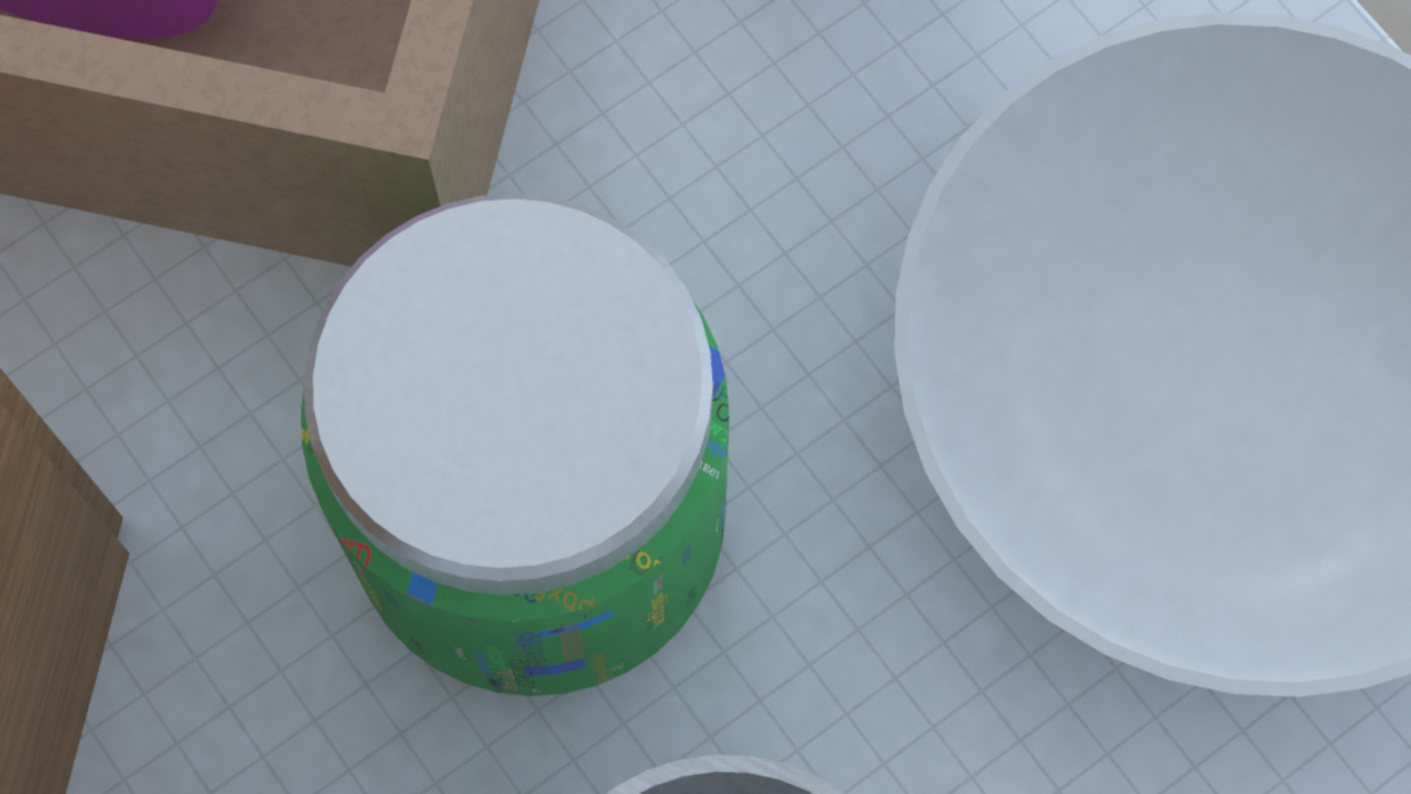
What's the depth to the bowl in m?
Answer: 0.571 m
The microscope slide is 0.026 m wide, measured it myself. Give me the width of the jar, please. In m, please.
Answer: 0.082 m
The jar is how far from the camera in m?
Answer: 0.465 m
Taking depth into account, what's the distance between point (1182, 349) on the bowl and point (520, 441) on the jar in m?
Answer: 0.18 m
